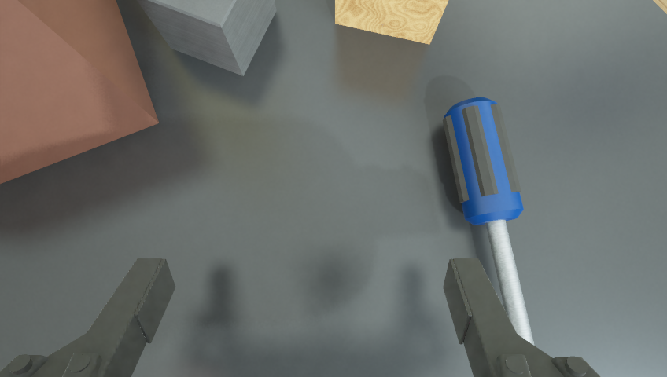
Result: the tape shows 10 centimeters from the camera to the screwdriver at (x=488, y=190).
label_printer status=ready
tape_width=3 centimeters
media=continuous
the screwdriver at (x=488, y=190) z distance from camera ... 10 centimeters.
